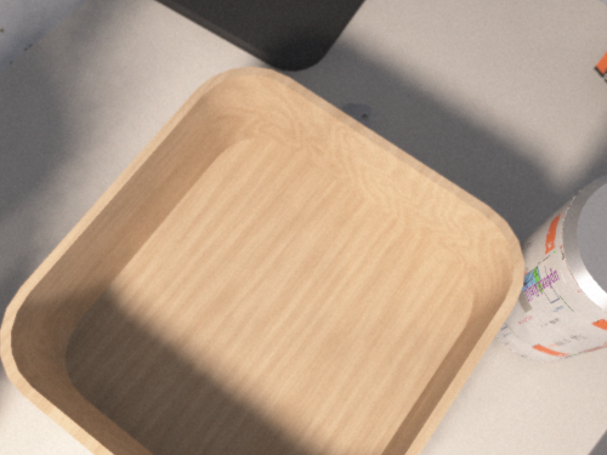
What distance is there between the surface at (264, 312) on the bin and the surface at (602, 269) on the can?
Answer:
About 182 mm.
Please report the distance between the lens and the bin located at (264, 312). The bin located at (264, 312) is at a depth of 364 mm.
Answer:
364 mm.
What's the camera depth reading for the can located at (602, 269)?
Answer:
About 251 mm.
